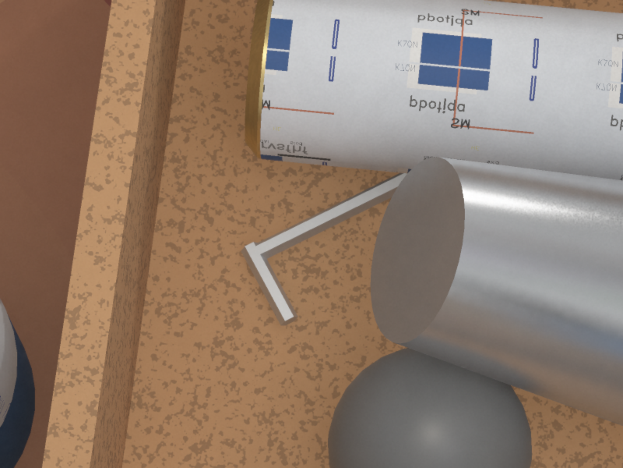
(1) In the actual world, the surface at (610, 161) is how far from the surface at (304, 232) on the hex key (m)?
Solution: 0.095 metres
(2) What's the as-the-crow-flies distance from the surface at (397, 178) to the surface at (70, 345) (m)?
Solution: 0.133 metres
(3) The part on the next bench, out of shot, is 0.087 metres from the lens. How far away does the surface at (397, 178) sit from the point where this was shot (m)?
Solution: 0.595 metres
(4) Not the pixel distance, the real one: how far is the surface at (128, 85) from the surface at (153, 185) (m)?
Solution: 0.054 metres
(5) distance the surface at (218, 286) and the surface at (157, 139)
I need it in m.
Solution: 0.048 metres
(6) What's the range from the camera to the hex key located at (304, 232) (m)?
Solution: 0.589 metres
